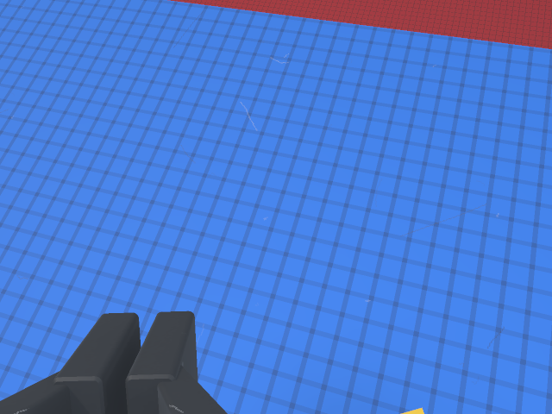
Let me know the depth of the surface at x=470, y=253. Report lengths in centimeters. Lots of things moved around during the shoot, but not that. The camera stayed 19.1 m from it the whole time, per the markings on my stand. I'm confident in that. I think there's been a mix-up: it looks like 19.1 centimetres, not 19.1 m.
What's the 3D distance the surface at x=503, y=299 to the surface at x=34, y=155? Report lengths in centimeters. around 19.6 centimetres
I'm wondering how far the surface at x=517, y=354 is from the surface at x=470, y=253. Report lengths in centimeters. around 3.7 centimetres
